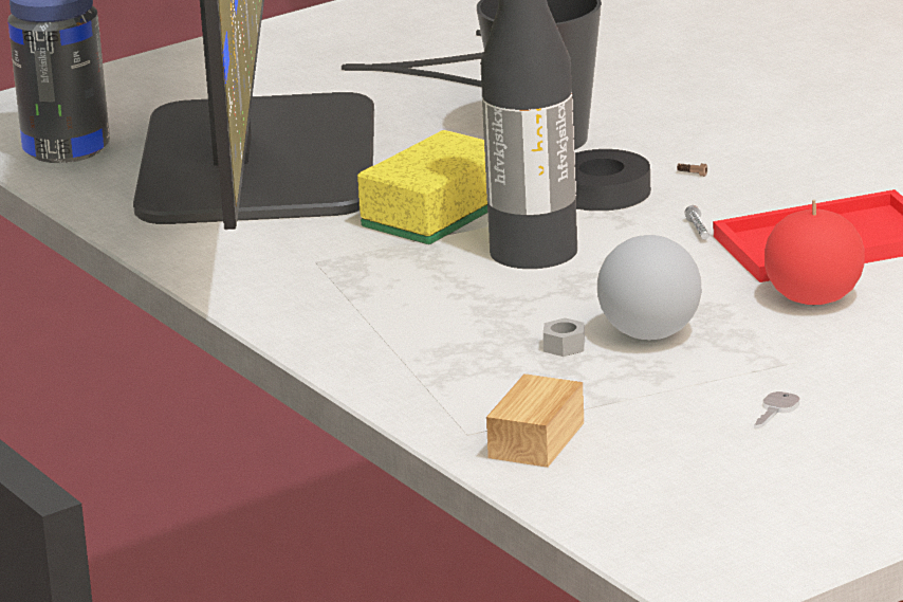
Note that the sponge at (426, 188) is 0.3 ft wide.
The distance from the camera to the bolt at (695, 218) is 7 ft.
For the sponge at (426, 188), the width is 0.3 ft.
